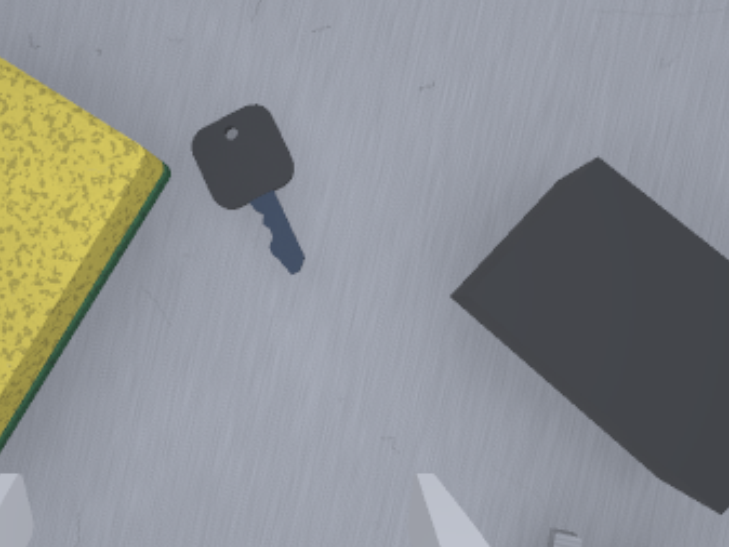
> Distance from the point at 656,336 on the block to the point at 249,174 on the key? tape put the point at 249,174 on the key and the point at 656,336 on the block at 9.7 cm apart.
9.7 cm
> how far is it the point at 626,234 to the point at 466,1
about 7.1 cm
